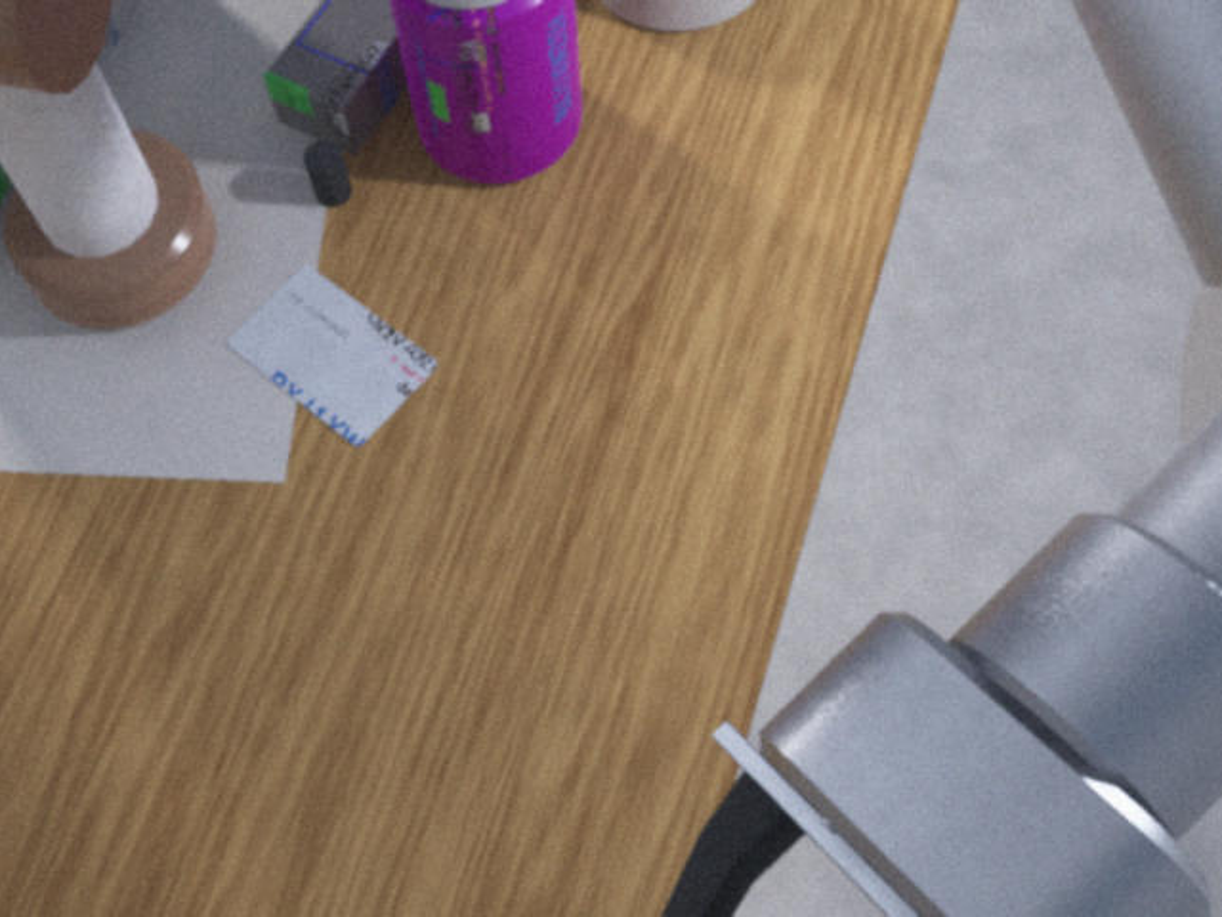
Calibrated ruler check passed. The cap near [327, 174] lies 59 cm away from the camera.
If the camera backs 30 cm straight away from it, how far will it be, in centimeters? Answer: 89
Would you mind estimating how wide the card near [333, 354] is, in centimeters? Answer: 4.3
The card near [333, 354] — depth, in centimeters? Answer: 58
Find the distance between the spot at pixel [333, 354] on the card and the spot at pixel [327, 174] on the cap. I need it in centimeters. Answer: 7
